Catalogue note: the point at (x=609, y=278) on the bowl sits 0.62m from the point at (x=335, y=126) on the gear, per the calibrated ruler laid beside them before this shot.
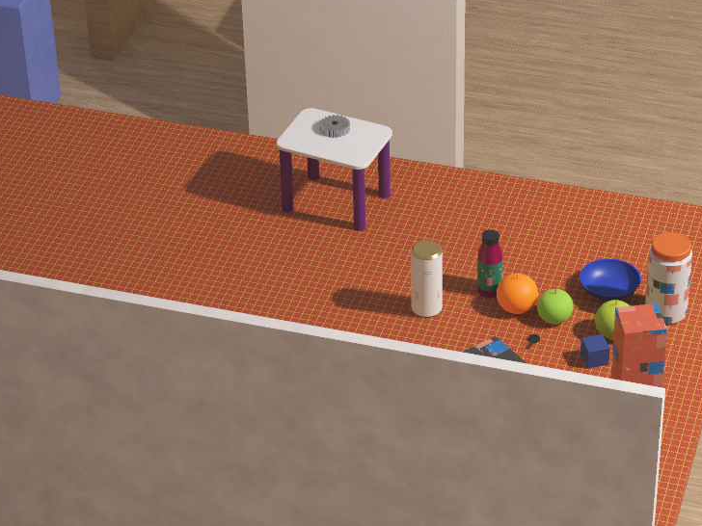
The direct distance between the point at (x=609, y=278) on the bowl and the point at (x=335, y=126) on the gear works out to 0.62m.
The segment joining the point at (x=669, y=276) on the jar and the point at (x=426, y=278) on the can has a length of 0.45m.
